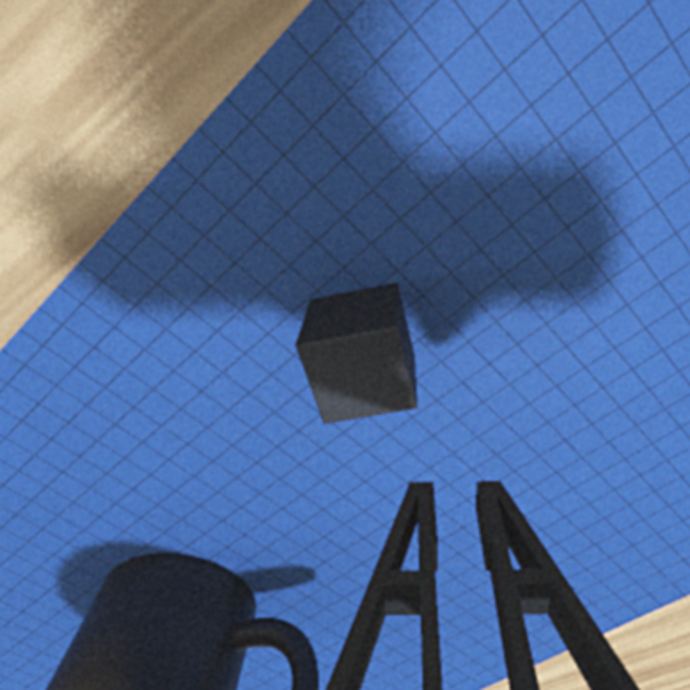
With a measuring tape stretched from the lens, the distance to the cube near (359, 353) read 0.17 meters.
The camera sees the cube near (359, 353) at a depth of 0.17 meters.
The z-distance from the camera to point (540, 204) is 0.17 meters.
